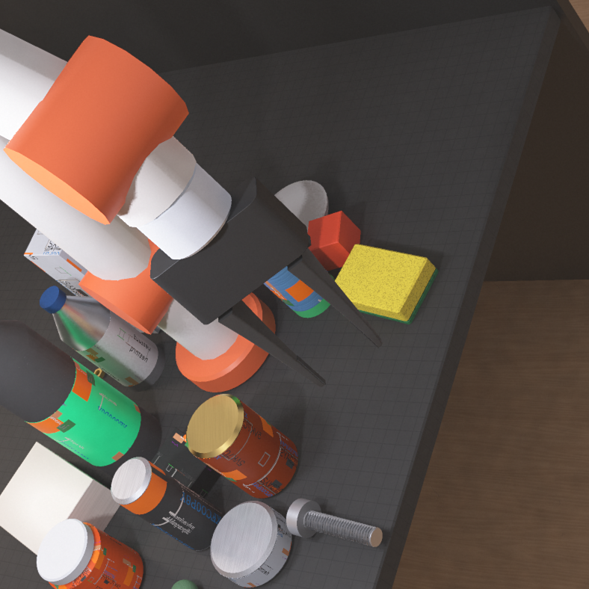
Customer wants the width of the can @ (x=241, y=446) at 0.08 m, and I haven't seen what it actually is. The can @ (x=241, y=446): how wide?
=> 0.07 m
